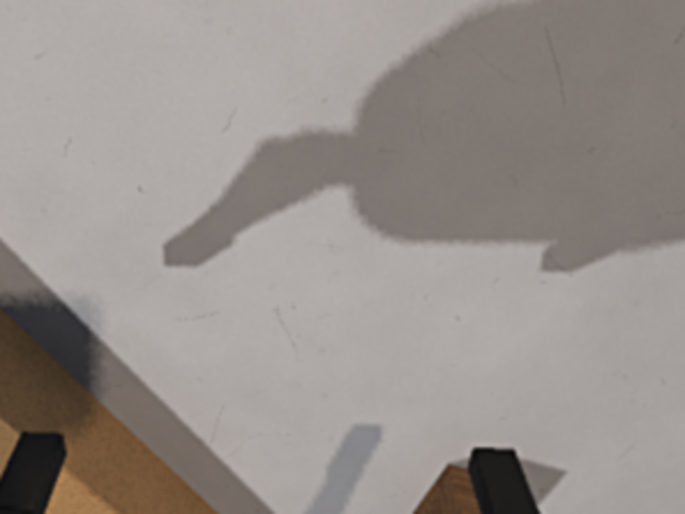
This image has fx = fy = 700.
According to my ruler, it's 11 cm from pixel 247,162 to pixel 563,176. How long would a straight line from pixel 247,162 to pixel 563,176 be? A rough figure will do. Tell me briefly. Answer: It comes to 11 cm.
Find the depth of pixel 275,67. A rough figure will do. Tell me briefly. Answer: The depth is 23 cm.
